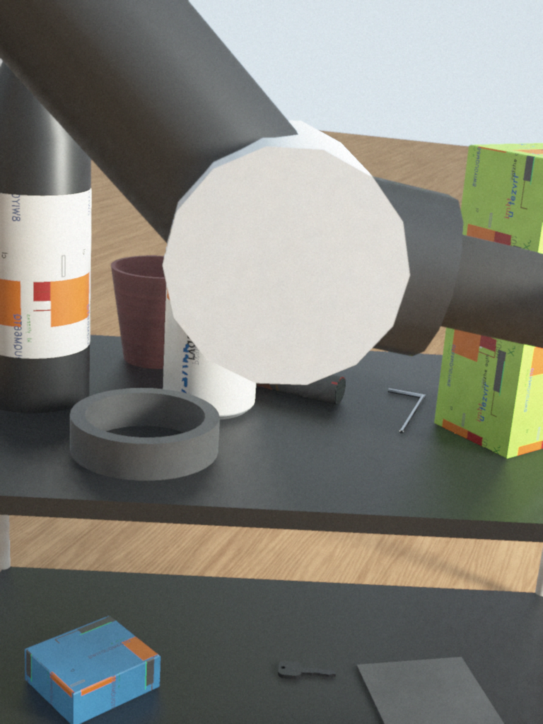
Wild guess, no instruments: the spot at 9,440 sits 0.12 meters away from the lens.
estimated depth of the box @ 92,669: 0.761 meters.
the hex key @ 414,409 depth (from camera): 0.748 meters.
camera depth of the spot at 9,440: 0.654 meters.
